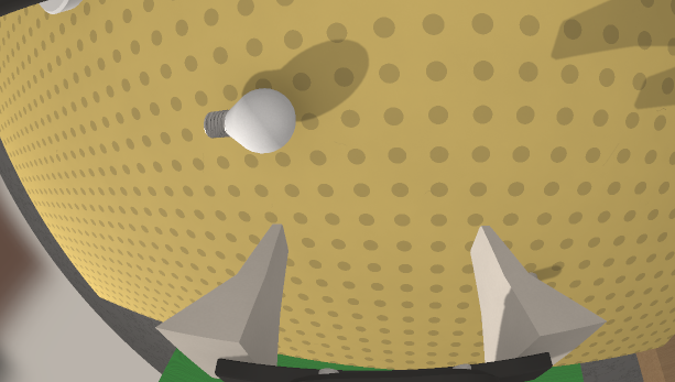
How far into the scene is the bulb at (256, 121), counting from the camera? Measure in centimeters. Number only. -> 16
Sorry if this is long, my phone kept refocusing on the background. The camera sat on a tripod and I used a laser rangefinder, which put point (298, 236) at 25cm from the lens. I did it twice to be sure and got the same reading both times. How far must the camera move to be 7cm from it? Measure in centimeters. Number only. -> 18
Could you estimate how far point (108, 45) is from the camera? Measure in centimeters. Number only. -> 18.9
